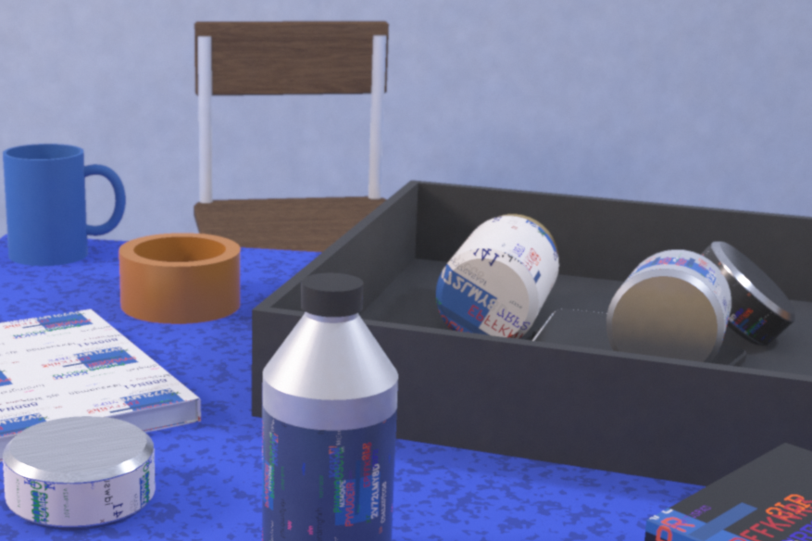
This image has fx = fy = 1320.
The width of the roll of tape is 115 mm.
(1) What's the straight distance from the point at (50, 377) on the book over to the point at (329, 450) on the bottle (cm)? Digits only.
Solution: 38.2
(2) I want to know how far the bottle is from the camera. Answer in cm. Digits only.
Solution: 75.1
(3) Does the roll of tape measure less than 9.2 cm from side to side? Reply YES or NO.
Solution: NO
